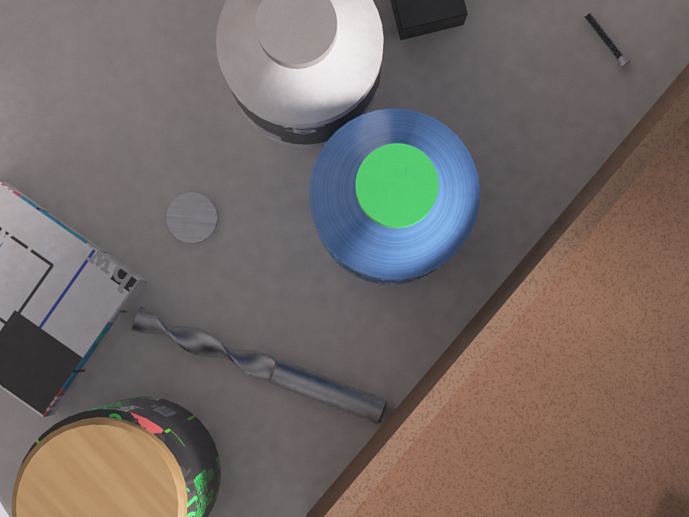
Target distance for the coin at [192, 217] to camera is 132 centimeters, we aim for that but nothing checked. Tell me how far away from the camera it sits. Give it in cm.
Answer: 80
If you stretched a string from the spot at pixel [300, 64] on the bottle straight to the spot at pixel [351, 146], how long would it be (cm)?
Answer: 4
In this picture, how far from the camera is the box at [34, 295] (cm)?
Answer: 77.2
